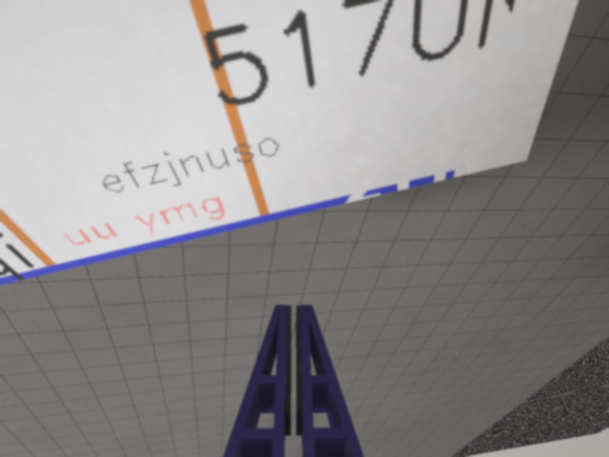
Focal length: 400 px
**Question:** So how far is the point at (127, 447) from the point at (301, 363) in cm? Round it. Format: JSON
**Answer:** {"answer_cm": 20}

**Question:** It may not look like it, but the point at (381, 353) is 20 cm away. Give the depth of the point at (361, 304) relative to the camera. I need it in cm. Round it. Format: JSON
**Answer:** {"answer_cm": 16}

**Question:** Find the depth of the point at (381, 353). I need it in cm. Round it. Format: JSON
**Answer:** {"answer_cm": 20}

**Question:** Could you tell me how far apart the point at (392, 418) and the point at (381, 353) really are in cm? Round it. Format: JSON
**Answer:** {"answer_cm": 11}

